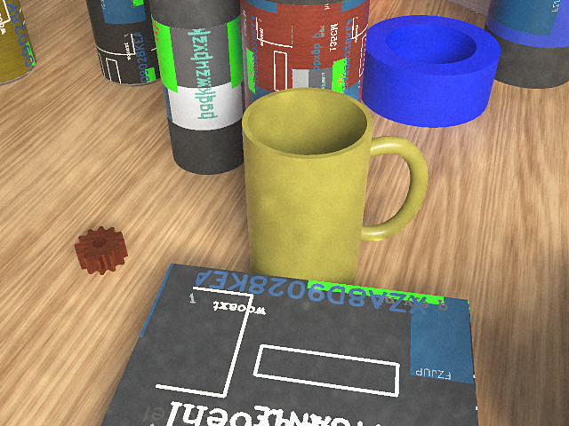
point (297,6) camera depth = 32cm
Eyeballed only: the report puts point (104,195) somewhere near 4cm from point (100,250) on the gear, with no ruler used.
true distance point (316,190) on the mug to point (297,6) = 10cm
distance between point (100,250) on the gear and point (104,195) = 7cm
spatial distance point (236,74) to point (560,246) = 24cm
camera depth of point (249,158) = 31cm
